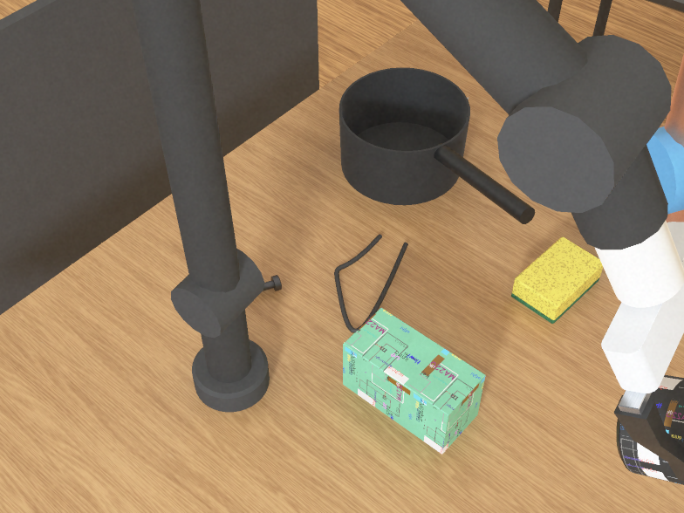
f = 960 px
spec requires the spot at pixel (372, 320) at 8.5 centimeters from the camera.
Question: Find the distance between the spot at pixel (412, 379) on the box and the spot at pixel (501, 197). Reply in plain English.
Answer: Roughly 25.8 centimeters in a straight line.

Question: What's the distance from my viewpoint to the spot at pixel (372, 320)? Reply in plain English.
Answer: Roughly 104.5 centimeters.

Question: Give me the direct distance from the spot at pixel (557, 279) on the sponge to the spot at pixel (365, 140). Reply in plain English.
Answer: approx 35.9 centimeters

